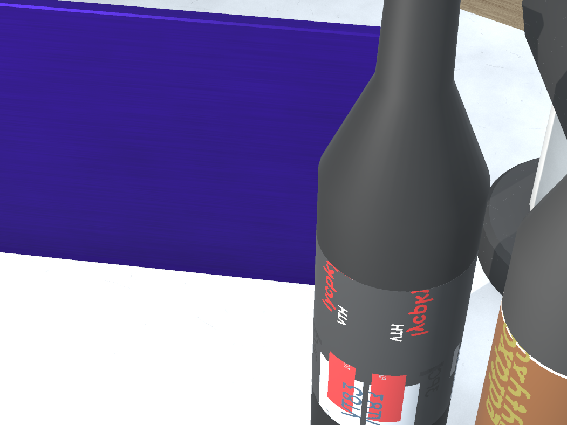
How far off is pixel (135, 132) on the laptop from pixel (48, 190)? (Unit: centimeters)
about 8.3 cm
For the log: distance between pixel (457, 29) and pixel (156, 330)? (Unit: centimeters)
about 31 cm
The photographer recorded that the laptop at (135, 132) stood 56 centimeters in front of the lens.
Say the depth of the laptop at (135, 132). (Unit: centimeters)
56 cm
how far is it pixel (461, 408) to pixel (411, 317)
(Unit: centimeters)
about 14.7 cm
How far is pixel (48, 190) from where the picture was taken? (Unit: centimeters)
about 60.9 cm
